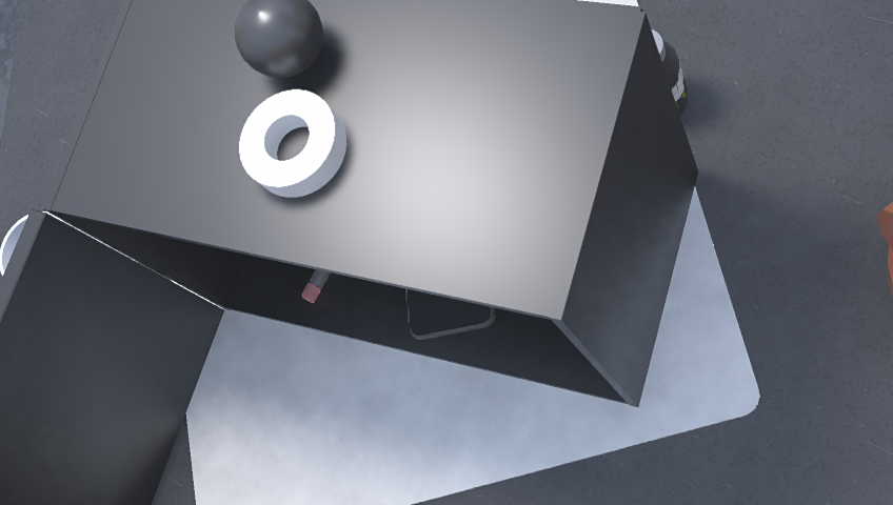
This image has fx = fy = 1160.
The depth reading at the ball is 718 mm.
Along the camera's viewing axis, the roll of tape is 718 mm out.
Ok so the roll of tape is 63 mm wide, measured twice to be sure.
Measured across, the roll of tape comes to 63 mm.
